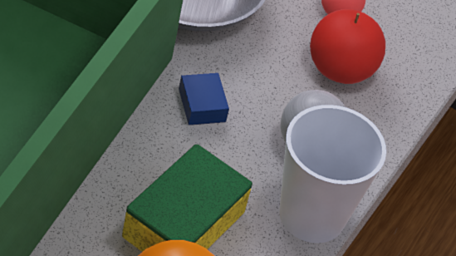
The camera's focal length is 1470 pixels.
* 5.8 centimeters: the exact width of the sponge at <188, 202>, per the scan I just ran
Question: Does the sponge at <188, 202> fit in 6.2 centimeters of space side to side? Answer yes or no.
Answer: Yes

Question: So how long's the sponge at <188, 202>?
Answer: 8.7 centimeters

